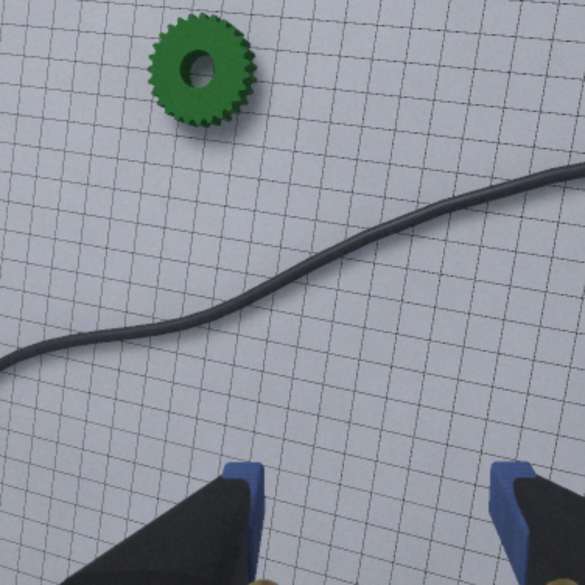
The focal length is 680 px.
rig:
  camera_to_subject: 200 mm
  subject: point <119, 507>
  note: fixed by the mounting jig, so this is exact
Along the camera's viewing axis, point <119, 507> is 200 mm out.
